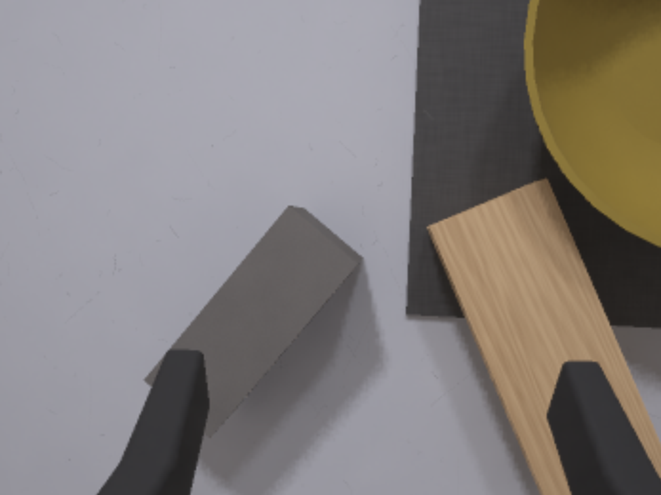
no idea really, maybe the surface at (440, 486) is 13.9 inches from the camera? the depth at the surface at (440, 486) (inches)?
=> The surface at (440, 486) sits about 11.5 inches away.
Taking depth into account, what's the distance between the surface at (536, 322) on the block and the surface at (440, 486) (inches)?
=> Estimated: 3.6 inches.
